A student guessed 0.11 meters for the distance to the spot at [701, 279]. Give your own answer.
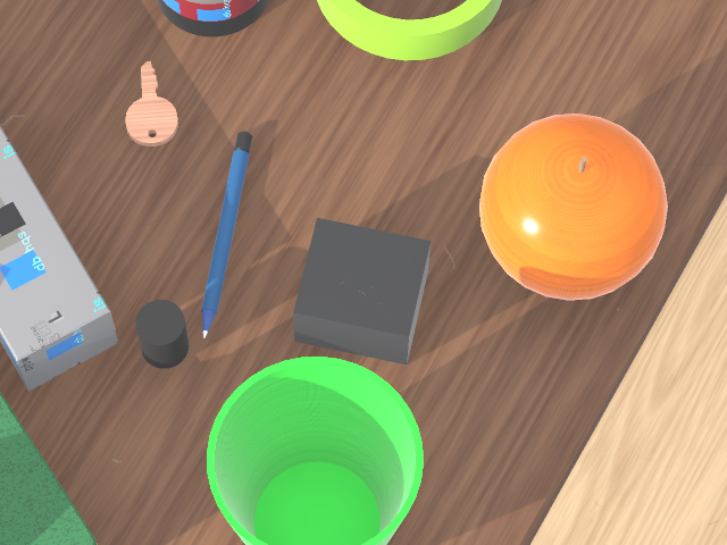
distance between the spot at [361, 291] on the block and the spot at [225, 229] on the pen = 0.079 meters
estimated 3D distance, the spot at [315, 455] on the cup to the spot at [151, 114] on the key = 0.187 meters
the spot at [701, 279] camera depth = 2.028 meters
